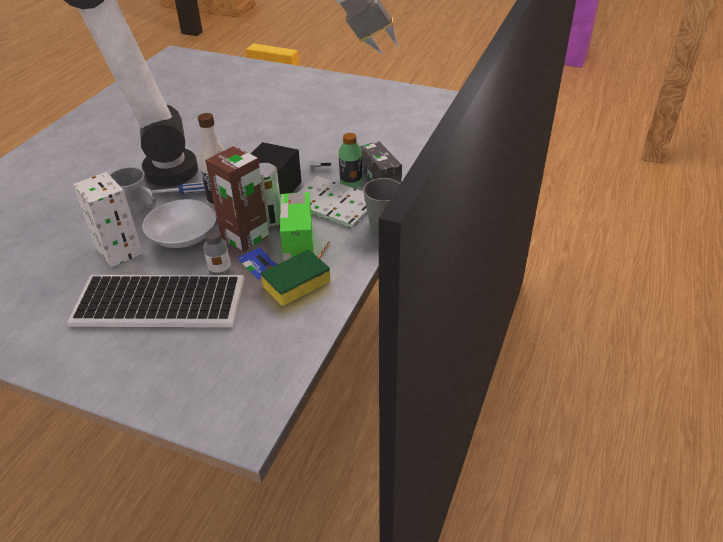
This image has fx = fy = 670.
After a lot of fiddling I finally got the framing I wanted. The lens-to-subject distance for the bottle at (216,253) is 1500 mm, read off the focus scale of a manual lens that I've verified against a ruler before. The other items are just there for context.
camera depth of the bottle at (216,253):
1500 mm
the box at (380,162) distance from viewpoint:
1776 mm
